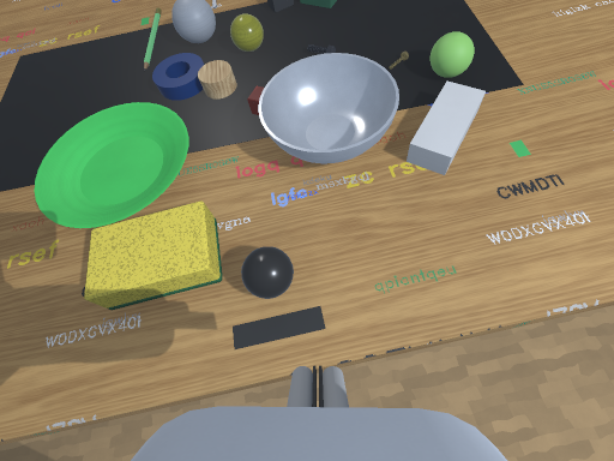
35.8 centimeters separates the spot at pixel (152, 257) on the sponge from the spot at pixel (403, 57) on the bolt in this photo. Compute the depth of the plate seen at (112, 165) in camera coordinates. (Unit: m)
0.38 metres.
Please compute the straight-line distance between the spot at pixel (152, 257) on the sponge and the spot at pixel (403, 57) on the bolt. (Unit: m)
0.358 metres.
